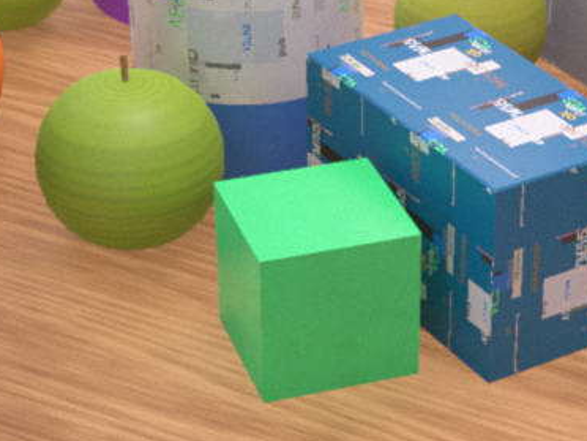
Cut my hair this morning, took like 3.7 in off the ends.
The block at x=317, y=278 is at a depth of 26.9 in.
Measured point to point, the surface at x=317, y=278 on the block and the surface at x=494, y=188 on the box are 2.5 in apart.
